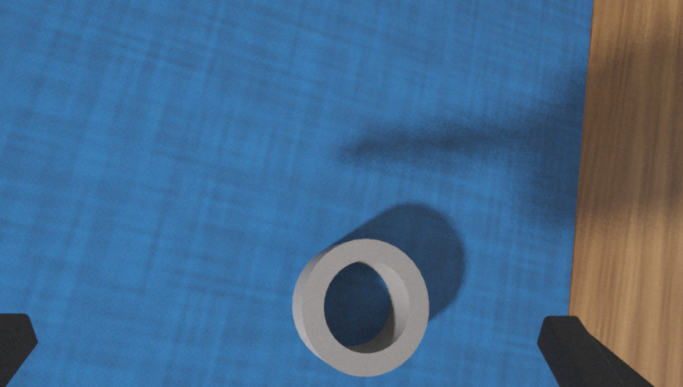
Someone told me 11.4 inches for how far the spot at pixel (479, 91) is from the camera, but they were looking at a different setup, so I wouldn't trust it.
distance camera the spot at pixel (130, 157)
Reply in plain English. The distance between the lens and the spot at pixel (130, 157) is 6.7 inches.
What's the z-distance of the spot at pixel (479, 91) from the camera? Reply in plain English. Measured from the camera, the spot at pixel (479, 91) is 8.5 inches away.
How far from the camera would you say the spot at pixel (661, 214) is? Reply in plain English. Along the camera's viewing axis, the spot at pixel (661, 214) is 9.3 inches out.
